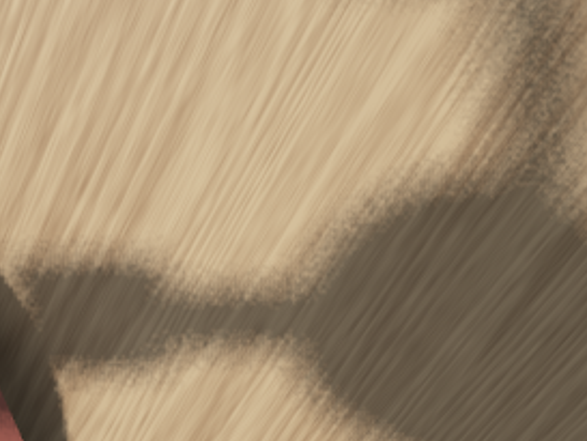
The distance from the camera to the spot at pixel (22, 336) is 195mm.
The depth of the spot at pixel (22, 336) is 195mm.
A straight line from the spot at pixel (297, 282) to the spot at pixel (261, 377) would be 27mm long.
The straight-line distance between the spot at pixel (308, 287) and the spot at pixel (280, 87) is 46mm.
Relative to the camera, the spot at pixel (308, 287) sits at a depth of 197mm.
